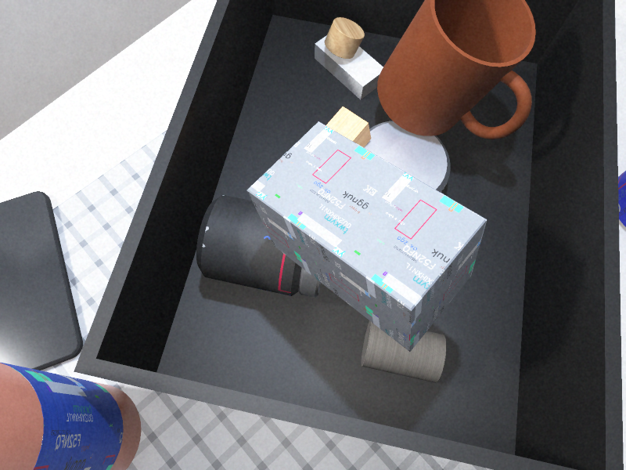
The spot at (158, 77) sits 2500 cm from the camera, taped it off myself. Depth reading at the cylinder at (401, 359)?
That's 35.5 cm.
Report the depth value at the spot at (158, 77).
That 2500 cm doesn't fit this picture. I'd estimate 48.8 cm.
